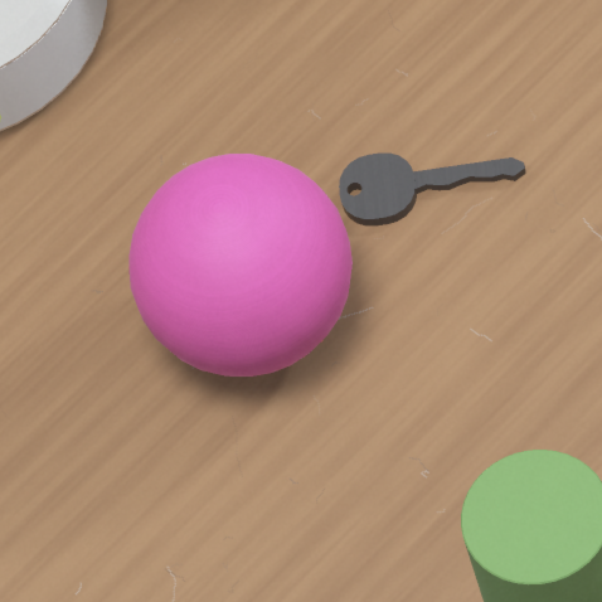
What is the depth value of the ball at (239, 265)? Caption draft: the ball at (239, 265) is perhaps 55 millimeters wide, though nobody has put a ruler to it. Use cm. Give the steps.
Physical size ≈ 5.6 cm
Edge pixels: (129, 265), (352, 265)
Apparent size = 352 - 129 = 223 px
Focal length ≈ 4100 px
Distance from the camera = focal length × physical size / apparent size = 4100 × 5.6 / 223 = 103.0 cm
